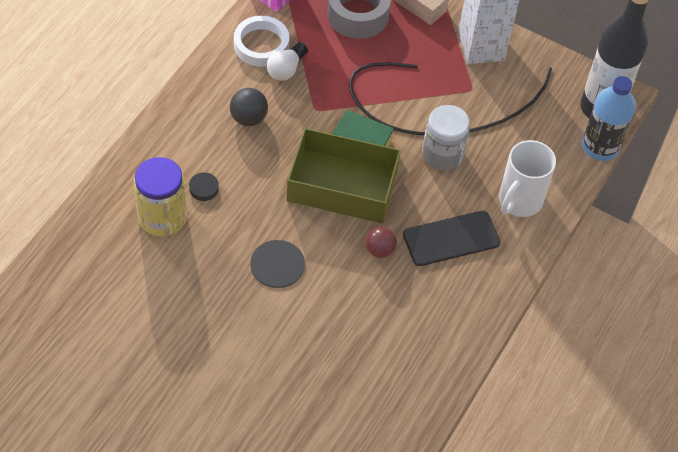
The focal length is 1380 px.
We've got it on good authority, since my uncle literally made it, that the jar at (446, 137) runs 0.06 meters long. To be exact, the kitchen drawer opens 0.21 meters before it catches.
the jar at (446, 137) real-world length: 0.06 meters
